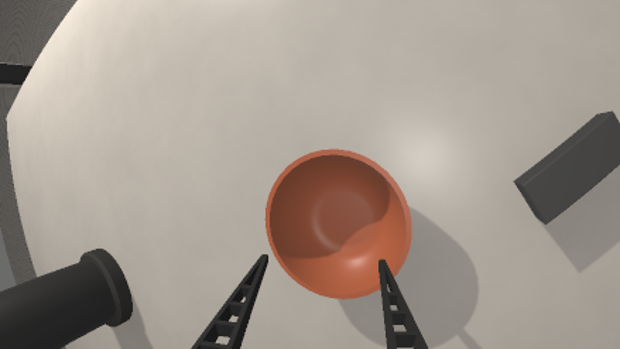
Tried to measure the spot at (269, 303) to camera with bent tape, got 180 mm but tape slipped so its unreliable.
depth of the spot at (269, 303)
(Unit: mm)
231 mm.
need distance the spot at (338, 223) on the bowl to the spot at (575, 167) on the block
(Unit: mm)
142 mm.
